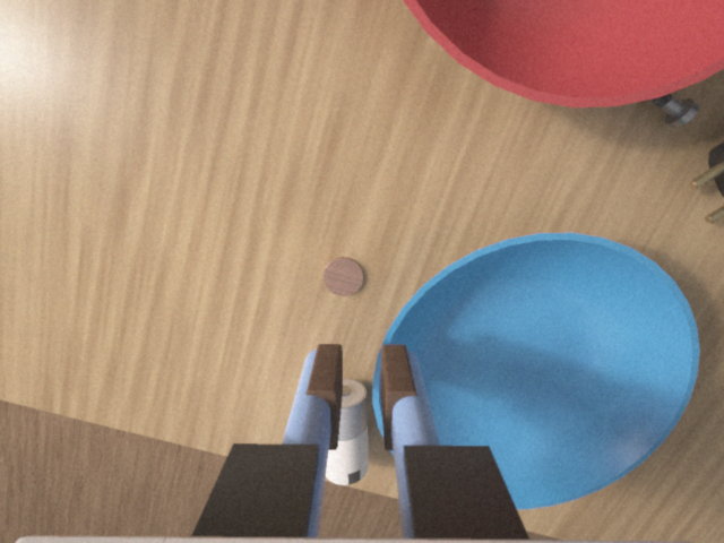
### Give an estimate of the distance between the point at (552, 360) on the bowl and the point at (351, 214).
Around 0.134 metres.

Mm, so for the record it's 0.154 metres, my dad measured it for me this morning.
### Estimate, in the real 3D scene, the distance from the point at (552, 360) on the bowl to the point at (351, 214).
From what you told me, 0.154 metres.

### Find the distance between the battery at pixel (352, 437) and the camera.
The camera is 0.219 metres from the battery at pixel (352, 437).

